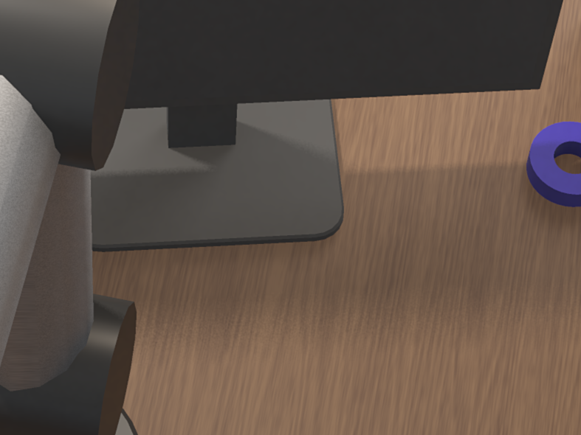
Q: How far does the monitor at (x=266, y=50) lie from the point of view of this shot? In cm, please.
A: Looks like 152 cm.
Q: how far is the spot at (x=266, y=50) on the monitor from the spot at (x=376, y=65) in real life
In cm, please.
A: Around 9 cm.
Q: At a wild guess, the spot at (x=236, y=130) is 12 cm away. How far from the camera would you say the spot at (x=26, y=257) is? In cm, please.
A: It's 104 cm away.
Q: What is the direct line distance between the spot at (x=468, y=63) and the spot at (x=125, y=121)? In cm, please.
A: approx 29 cm
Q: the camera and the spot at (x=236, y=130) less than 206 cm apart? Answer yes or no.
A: yes
